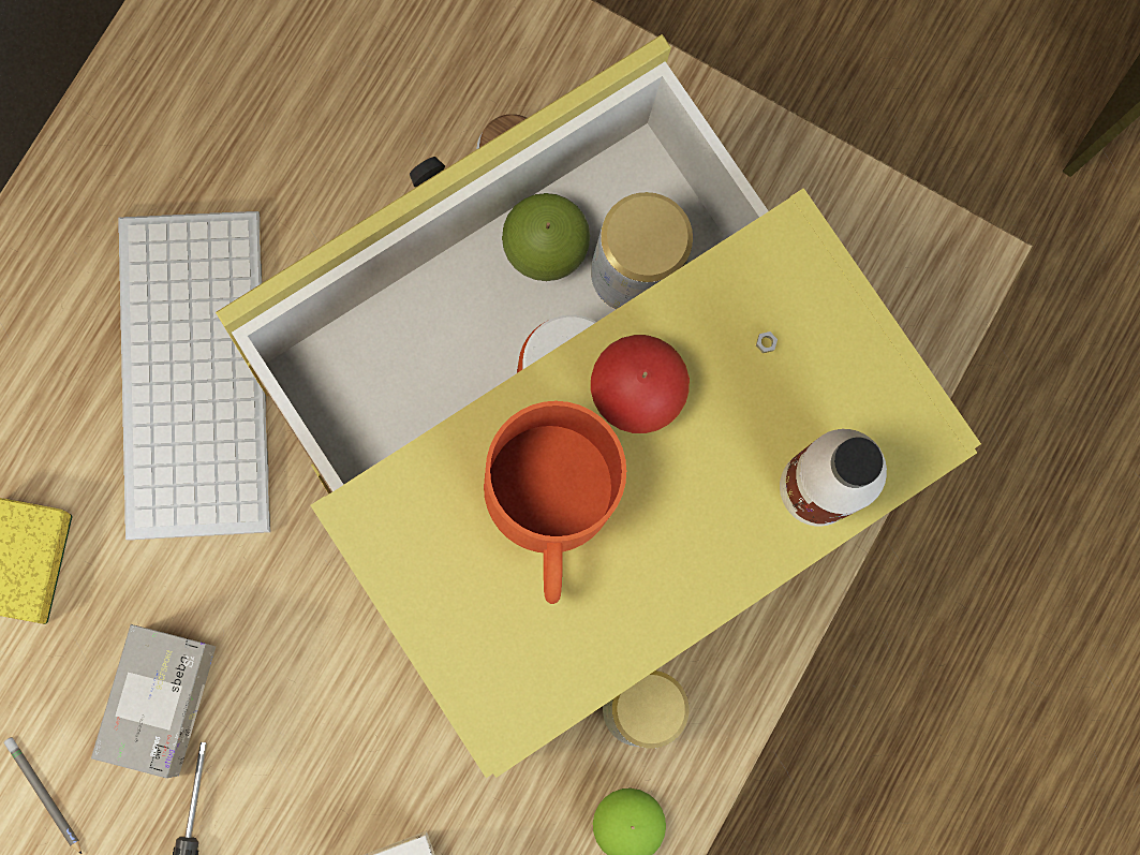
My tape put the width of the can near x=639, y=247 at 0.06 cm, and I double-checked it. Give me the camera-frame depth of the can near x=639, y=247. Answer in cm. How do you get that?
0.06 cm can't be right, so I'll go by the picture.
True size ≈ 6.3 cm
Edges: (611, 207), (659, 281)
Size in pixels = √((659 - 611)² + (281 - 207)²) = 88 px
Focal length ≈ 1990 px
Distance = focal length · true size / size in pixels = 1990 · 6.3 / 88 = 142.5 cm
